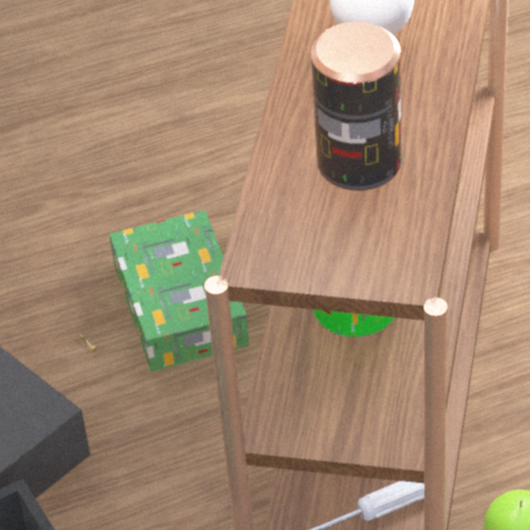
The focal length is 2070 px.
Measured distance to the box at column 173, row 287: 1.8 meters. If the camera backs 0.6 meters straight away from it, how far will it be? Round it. 2.4 meters
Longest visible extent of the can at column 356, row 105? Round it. 0.1 meters
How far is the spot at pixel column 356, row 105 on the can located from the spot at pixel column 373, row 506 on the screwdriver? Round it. 0.4 meters
